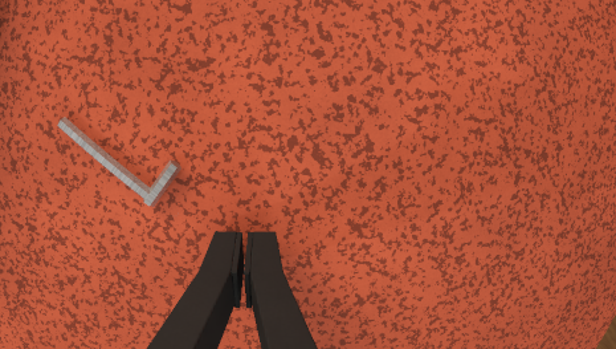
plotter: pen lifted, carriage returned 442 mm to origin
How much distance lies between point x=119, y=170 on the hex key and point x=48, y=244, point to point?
50 mm
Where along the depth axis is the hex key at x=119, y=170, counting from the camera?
116 mm
